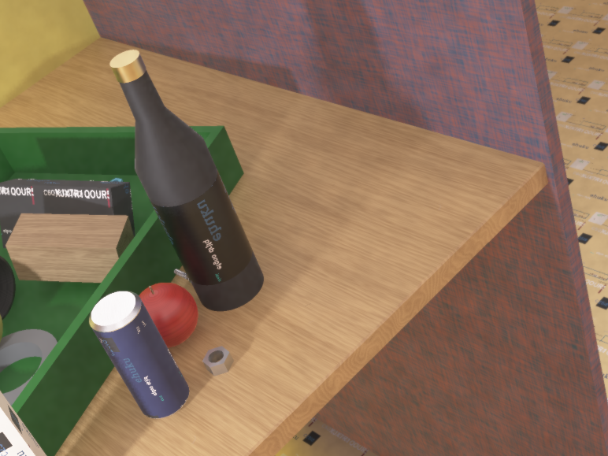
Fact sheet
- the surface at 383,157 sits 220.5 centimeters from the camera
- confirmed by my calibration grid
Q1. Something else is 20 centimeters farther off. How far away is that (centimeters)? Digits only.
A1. 240.5

